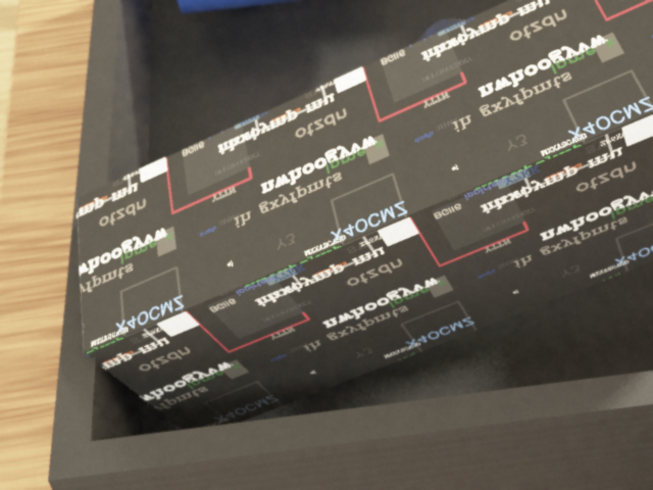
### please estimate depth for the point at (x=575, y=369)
387 mm.

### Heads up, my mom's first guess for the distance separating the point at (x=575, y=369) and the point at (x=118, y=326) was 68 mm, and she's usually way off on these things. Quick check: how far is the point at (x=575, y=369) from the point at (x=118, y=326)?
176 mm.

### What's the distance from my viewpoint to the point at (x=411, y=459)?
296 mm.

